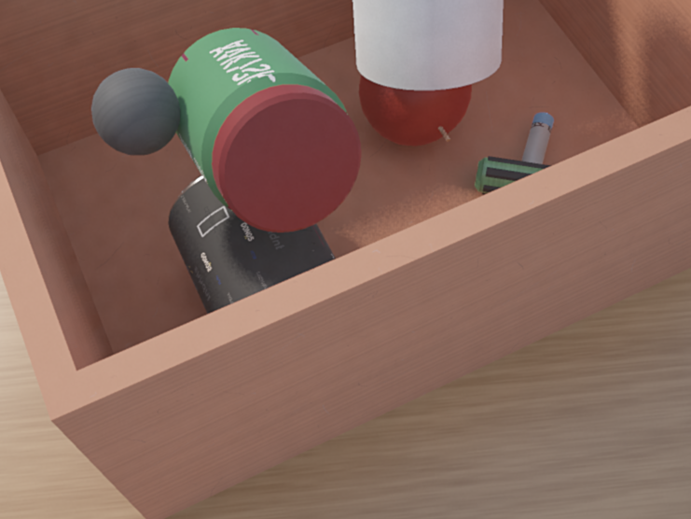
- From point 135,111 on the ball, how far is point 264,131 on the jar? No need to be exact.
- Close to 6 centimetres.
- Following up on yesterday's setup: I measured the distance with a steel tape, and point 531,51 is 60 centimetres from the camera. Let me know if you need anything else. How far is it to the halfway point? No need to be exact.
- It works out to 30 centimetres.
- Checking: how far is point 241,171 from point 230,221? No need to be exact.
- Straight line: 8 centimetres.
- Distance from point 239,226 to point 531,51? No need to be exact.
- Straight line: 26 centimetres.
